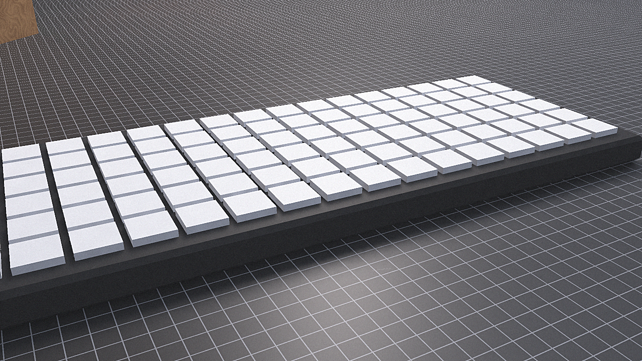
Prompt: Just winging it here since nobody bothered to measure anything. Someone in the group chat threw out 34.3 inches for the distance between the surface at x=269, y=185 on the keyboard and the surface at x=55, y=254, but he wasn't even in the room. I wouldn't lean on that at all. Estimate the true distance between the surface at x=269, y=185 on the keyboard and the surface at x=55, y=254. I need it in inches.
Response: 3.4 inches

